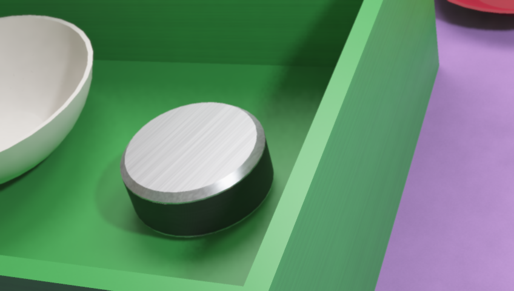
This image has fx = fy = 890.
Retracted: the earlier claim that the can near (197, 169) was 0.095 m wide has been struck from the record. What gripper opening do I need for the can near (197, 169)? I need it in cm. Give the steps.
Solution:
Distance from the camera: about 49.5 cm
Edge pixels: (126, 187), (268, 152)
Apparent span = sqrt((268 - 126)^2 + (187 - 152)^2) = 146 px
Physical span = distance from the camera * apparent span / focal length = 49.5 * 146 / 890 = 8.1 cm
